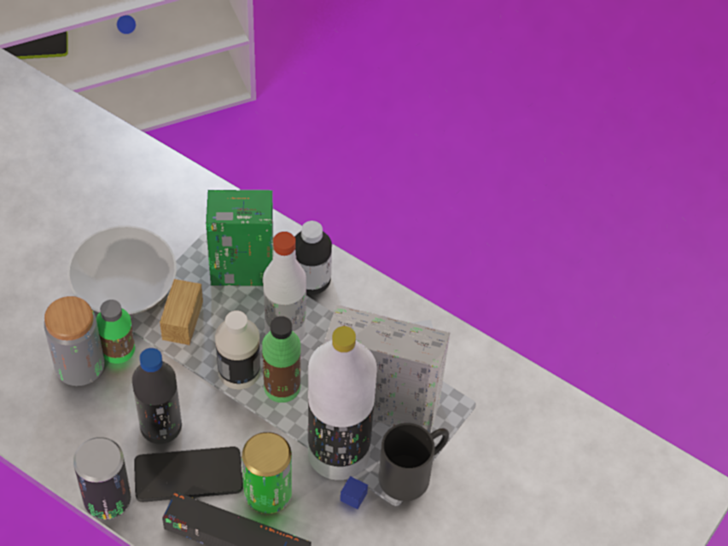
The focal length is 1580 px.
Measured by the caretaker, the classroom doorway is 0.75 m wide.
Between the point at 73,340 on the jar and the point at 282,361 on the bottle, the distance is 0.3 m.
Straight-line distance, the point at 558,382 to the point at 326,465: 0.4 m.
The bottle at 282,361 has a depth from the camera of 2.2 m.
